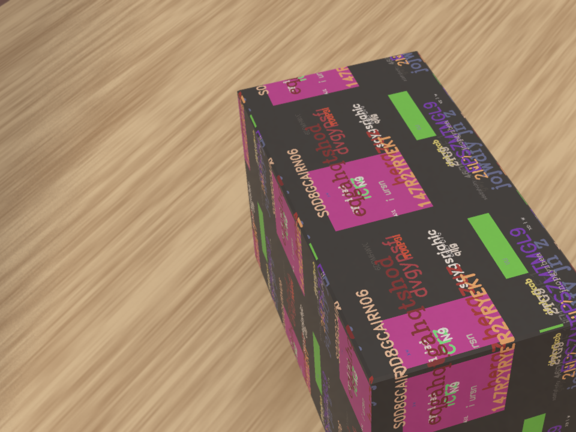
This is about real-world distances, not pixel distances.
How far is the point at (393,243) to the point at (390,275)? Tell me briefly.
approx 1.2 centimeters

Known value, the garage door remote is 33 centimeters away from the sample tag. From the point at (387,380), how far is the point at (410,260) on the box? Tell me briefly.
About 3.9 centimeters.

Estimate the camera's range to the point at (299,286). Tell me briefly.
I'd estimate 29.4 centimeters.

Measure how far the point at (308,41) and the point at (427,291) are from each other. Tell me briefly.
Straight line: 24.6 centimeters.

